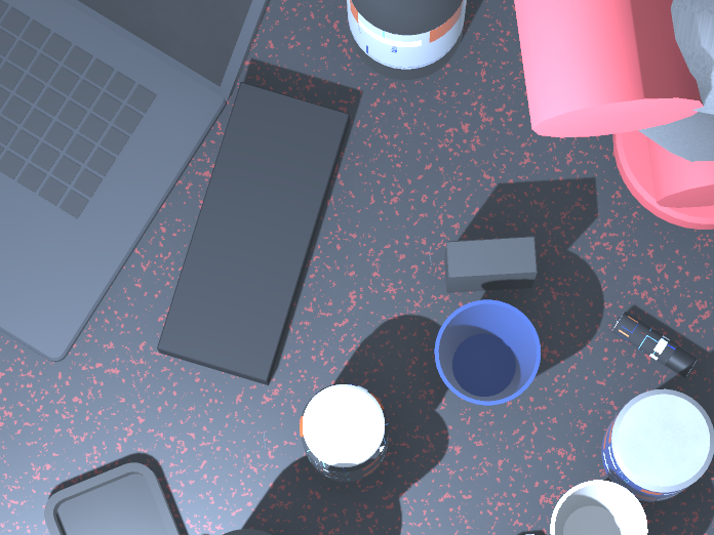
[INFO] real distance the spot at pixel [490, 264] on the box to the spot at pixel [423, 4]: 0.2 m
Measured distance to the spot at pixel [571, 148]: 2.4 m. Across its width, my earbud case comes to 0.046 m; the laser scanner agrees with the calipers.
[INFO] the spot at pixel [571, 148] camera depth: 2.4 m
